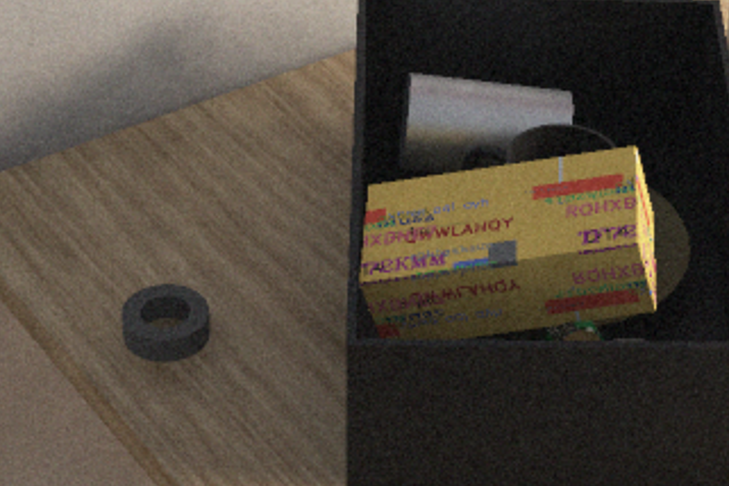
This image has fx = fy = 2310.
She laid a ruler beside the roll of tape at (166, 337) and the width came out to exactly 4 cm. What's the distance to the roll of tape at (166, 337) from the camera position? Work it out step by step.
True size ≈ 4.0 cm (your figure)
Endpoints: (124, 327), (208, 319)
Size in the image = √((208 − 124)² + (327 − 319)²) = 84 px
Distance from the camera = focal length × true size ÷ size in the image = 2310 × 4.0 ÷ 84 = 110.0 cm
